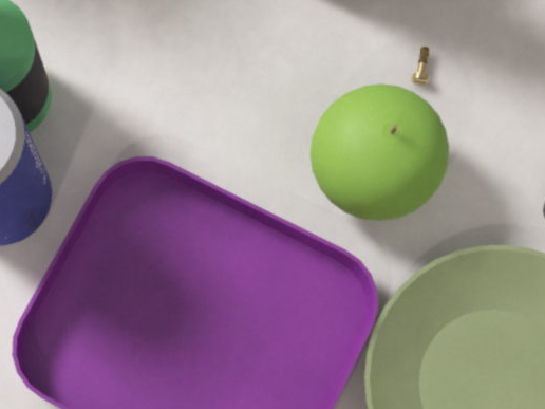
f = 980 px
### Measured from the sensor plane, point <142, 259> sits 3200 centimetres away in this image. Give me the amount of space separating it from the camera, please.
I think there's been a mix-up: it looks like 60.4 centimetres, not 3200 centimetres.

